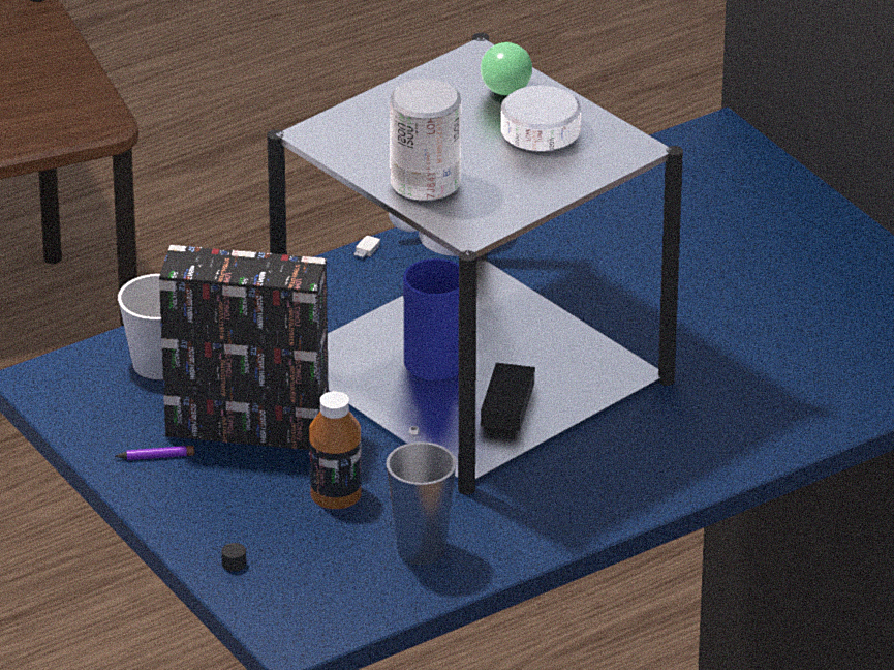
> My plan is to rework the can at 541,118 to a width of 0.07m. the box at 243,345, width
0.18m.
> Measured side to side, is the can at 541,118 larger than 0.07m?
Yes.
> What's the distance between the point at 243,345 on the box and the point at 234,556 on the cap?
0.25m.
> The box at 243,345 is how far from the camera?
4.91m.
